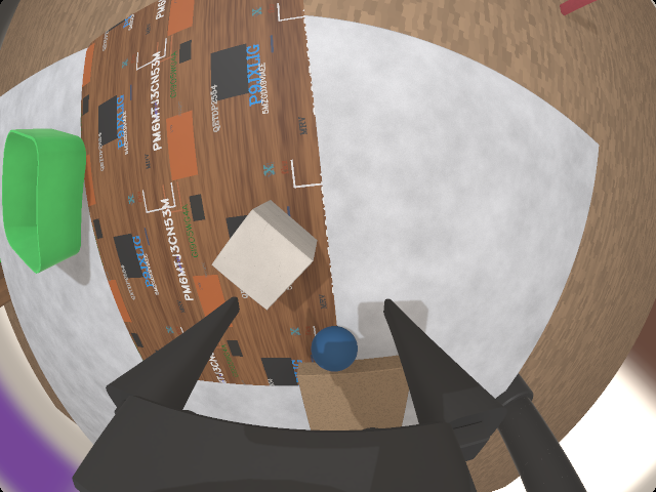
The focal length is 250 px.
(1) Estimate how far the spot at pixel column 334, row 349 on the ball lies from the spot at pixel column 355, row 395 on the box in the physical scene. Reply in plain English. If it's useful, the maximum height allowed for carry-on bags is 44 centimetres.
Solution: 8.8 centimetres or so.
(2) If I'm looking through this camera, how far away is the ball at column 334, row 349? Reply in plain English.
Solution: About 20 centimetres from the camera.
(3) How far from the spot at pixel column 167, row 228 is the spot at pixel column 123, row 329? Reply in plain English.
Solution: Estimated: 18.4 centimetres.
